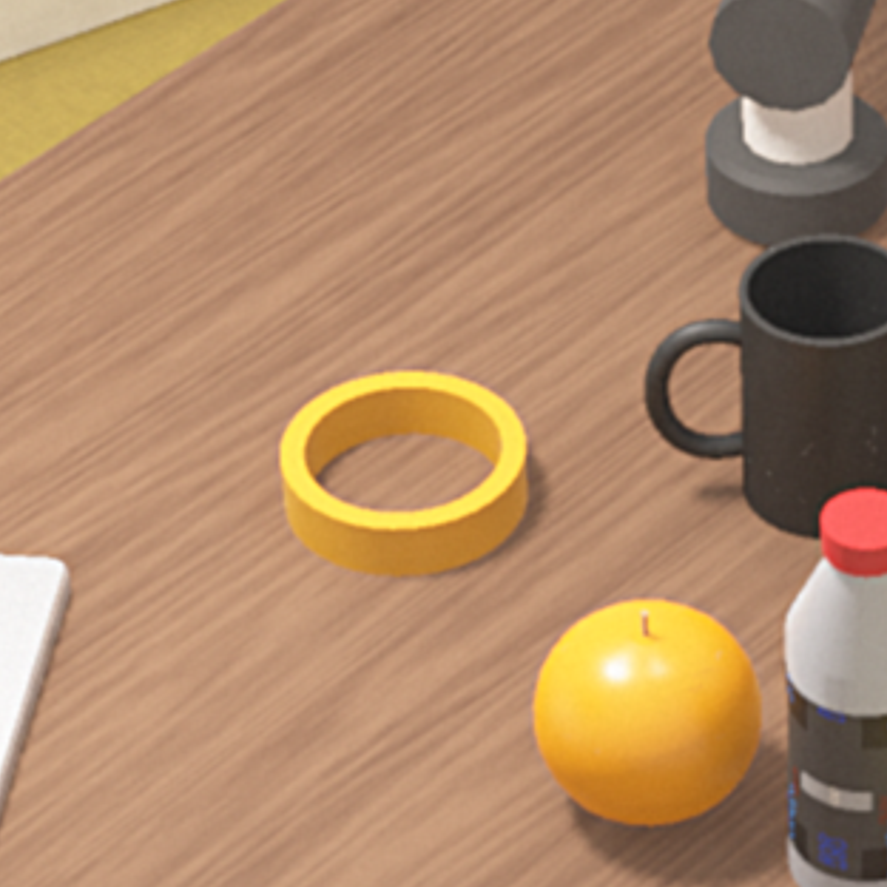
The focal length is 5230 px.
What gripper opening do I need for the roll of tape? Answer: about 9 centimetres
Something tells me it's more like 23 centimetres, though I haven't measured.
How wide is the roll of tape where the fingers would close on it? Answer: about 9 centimetres
